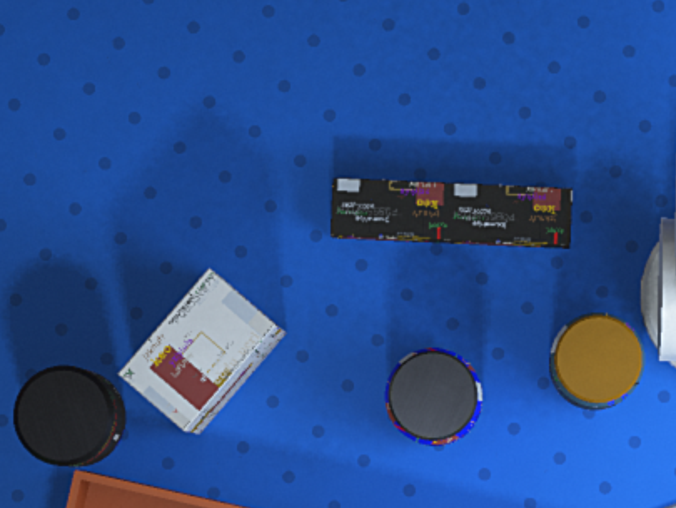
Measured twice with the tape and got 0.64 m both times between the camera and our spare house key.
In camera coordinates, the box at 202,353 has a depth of 3.1 m.
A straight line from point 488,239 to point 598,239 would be 0.1 m long.
